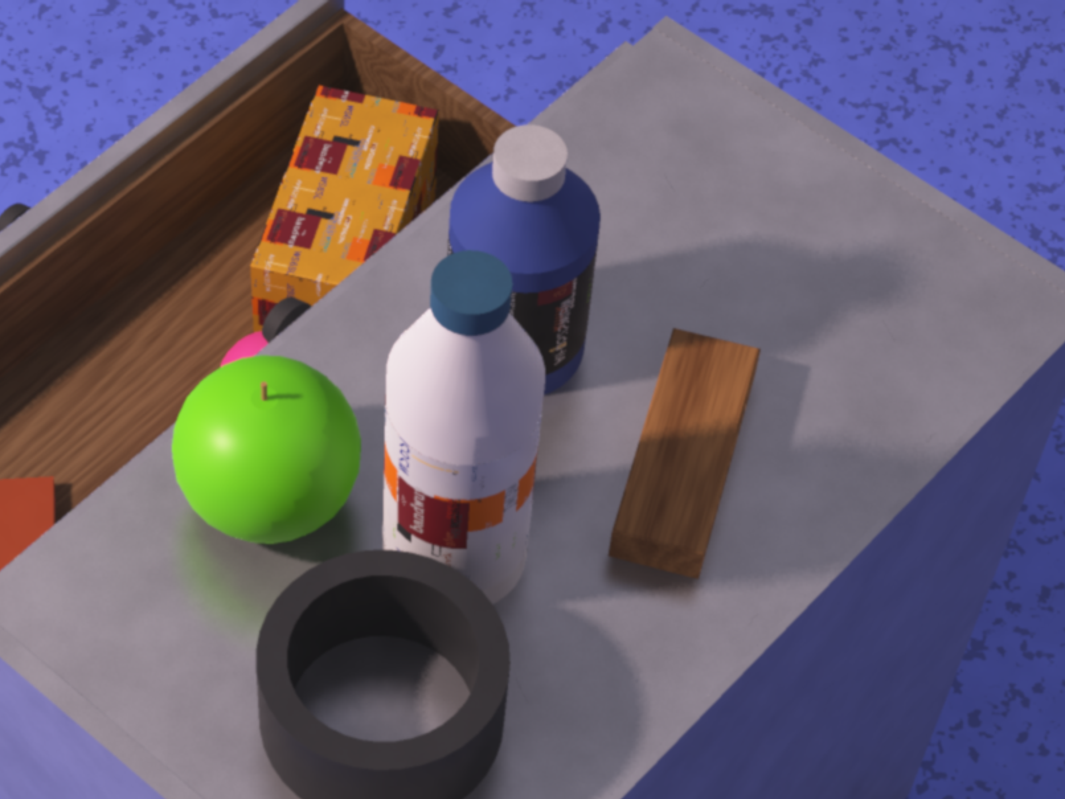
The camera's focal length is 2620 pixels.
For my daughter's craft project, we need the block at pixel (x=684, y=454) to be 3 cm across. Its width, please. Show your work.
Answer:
Distance from the camera ≈ 112.2 cm
Edge pixels: (639, 440), (729, 464)
Size in the image = √((729 - 639)² + (464 - 440)²) = 93 px
Physical size = distance from the camera · size in the image / focal length = 112.2 · 93 / 2620 = 4.0 cm
